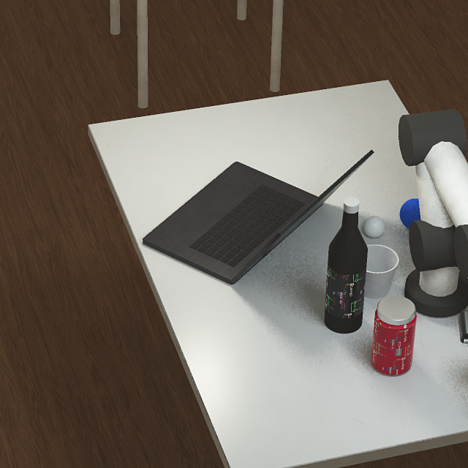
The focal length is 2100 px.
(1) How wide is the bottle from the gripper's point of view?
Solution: Just about 0.07m.
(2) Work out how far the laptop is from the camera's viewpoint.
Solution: Roughly 4.39m.
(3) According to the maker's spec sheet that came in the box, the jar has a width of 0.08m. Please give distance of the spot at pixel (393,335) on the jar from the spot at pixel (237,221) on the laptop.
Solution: Straight line: 0.57m.
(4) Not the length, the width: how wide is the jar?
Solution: The answer is 0.08m.
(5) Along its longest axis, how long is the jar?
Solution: 0.16m end to end.
